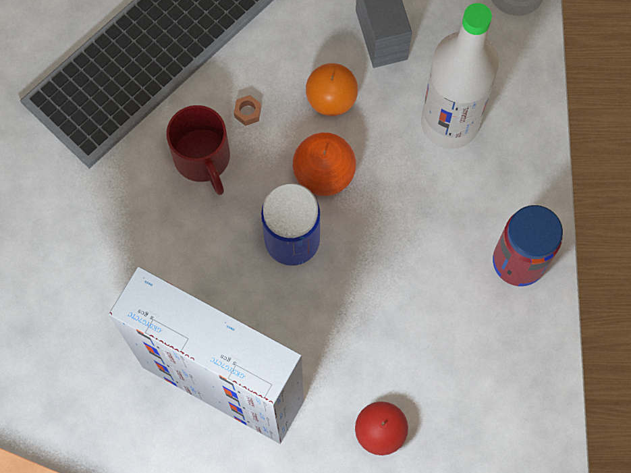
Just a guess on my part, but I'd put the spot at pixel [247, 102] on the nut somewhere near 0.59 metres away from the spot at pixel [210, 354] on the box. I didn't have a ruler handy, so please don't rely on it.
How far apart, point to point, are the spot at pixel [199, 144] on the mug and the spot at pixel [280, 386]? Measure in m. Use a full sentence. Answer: Taking depth into account, the spot at pixel [199, 144] on the mug and the spot at pixel [280, 386] are 0.47 metres apart.
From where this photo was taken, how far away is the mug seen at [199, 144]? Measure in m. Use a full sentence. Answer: In camera coordinates, the mug seen at [199, 144] has a depth of 1.67 metres.
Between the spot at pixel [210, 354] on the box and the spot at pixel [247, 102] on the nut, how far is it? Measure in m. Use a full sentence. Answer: The direct distance between the spot at pixel [247, 102] on the nut and the spot at pixel [210, 354] on the box works out to 0.47 metres.
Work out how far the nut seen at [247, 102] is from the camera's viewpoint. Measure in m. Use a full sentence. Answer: Along the camera's viewing axis, the nut seen at [247, 102] is 1.68 metres out.
